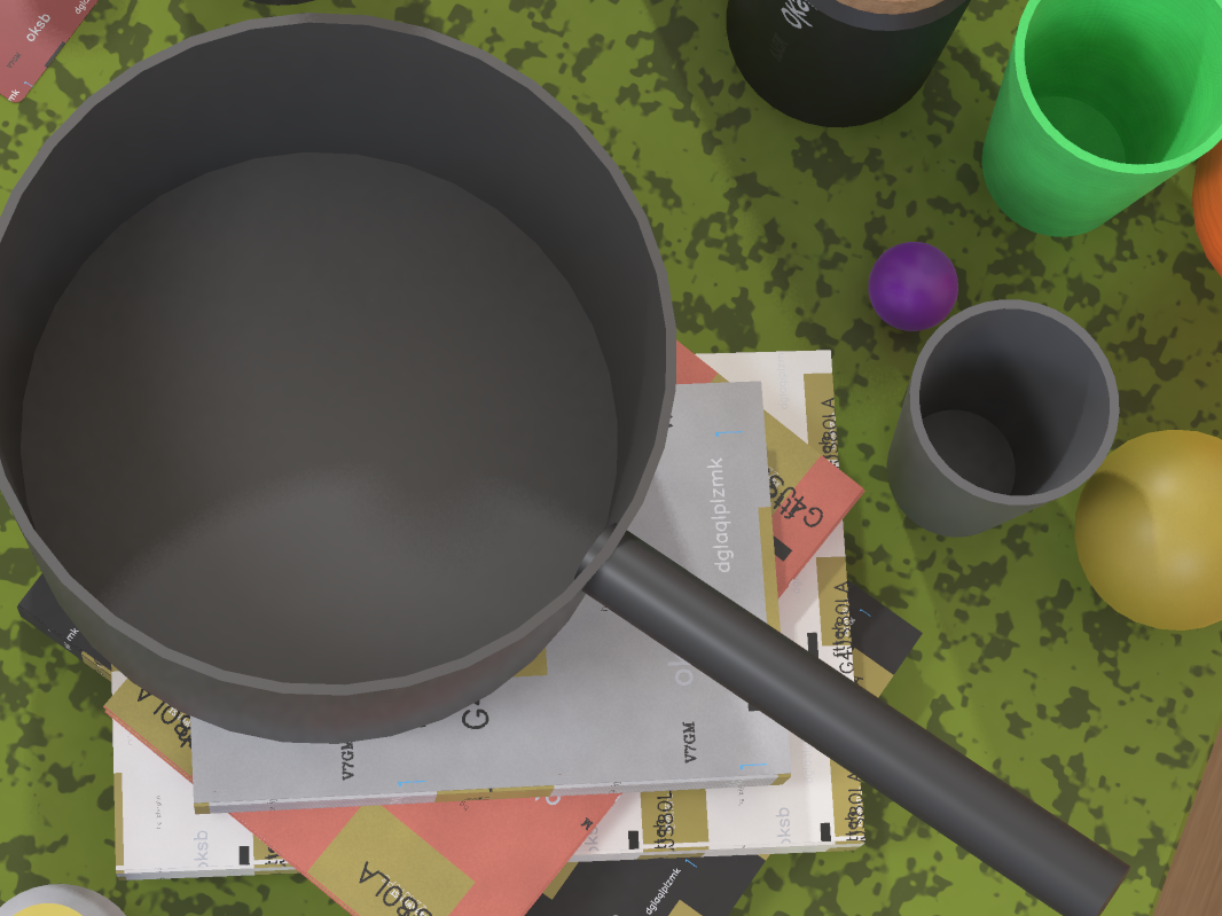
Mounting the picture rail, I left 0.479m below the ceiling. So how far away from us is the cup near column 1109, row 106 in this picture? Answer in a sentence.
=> Along the camera's viewing axis, the cup near column 1109, row 106 is 1.18m out.
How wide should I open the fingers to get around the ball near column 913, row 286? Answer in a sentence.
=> The width across the ball near column 913, row 286 works out to 0.03m.
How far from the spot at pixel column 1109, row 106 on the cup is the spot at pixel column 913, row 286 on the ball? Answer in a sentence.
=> The 3D distance between the spot at pixel column 913, row 286 on the ball and the spot at pixel column 1109, row 106 on the cup comes to 0.105m.
